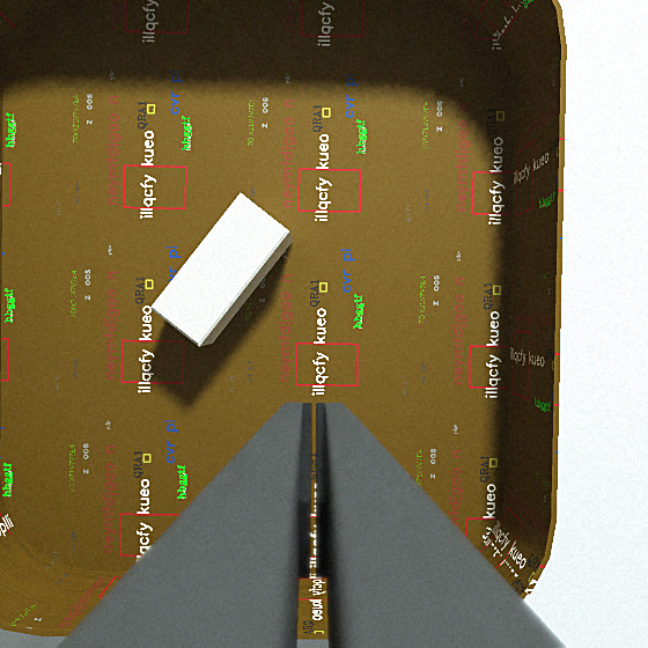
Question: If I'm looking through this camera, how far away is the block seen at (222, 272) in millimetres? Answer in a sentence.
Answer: The block seen at (222, 272) sits 243 millimetres from the camera.

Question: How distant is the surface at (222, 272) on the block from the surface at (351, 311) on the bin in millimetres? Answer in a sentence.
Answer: Measured point to point, the surface at (351, 311) on the bin and the surface at (222, 272) on the block are 67 millimetres apart.

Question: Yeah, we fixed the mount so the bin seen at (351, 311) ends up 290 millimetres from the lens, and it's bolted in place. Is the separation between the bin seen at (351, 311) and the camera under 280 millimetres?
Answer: no

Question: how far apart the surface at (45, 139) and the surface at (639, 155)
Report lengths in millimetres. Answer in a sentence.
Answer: The 3D distance between the surface at (45, 139) and the surface at (639, 155) comes to 300 millimetres.

